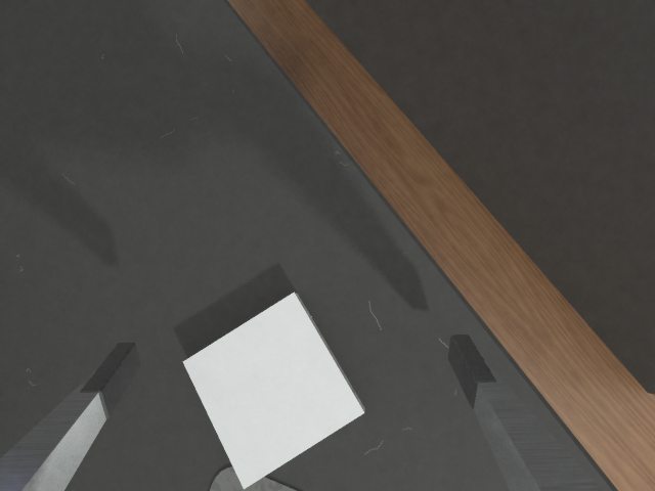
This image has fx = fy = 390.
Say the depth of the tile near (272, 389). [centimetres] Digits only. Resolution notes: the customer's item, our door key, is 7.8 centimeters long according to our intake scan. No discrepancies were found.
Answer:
14.4
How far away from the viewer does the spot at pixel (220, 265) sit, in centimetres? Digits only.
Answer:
16.5
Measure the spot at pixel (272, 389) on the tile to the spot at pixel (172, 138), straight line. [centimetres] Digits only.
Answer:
12.1
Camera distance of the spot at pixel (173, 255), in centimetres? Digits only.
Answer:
16.9
